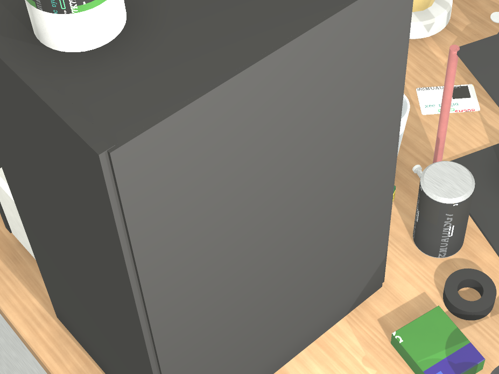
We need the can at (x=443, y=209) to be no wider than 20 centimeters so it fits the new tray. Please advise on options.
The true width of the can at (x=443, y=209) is 6 centimeters.
